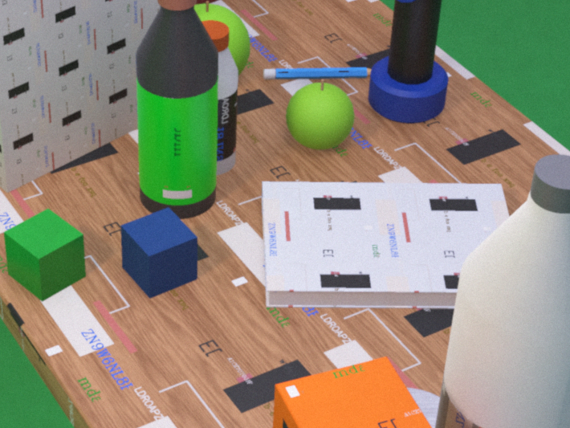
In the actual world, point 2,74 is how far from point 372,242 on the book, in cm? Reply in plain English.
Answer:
The direct distance between point 372,242 on the book and point 2,74 works out to 32.5 centimetres.
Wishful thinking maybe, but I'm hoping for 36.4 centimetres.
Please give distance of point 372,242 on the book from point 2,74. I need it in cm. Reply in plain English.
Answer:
The vector from point 372,242 on the book to point 2,74 has a length of 32.5 centimetres.
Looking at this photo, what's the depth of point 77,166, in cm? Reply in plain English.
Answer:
The z-distance from the camera to point 77,166 is 124.9 centimetres.
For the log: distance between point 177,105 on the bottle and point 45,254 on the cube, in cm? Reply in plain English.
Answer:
A straight line from point 177,105 on the bottle to point 45,254 on the cube would be 15.6 centimetres long.
